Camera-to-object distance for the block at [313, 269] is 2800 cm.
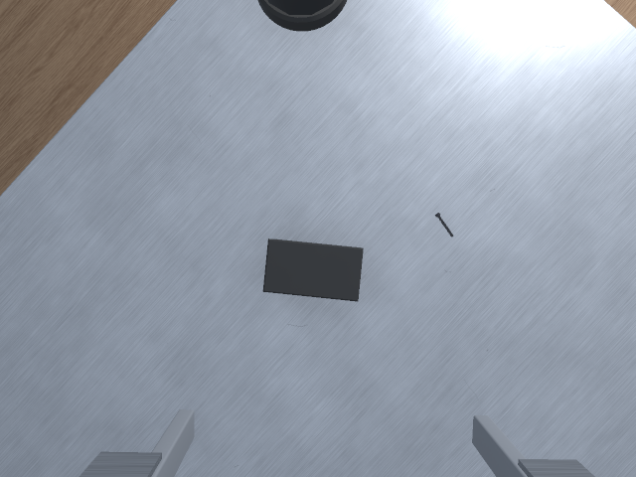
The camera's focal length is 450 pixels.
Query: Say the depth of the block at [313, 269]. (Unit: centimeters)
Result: Roughly 37.8 cm. The 2800 cm figure must have the wrong number or unit.
